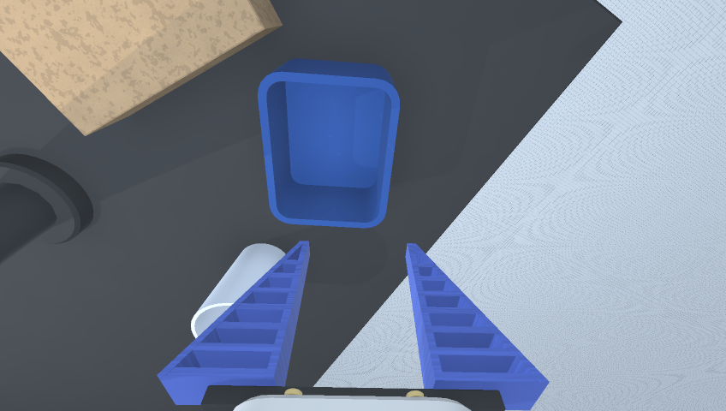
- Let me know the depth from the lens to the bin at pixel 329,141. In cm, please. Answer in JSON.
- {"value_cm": 27}
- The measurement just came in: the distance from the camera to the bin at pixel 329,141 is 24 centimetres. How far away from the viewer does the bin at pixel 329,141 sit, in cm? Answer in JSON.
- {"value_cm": 24}
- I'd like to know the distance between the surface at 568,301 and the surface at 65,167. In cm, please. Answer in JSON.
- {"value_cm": 187}
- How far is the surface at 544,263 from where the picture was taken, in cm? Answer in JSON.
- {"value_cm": 140}
